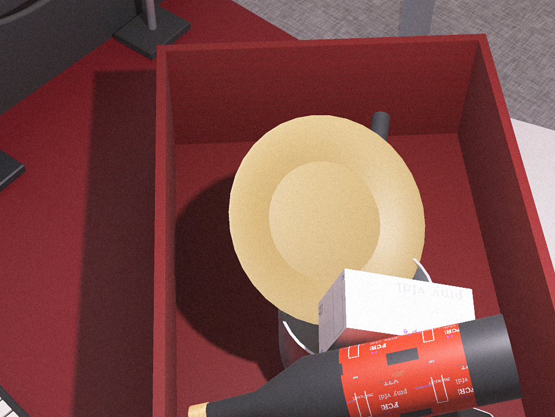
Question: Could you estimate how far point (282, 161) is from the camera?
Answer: Approximately 105.8 cm

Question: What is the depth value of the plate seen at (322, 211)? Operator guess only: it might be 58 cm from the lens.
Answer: Approximately 107 cm

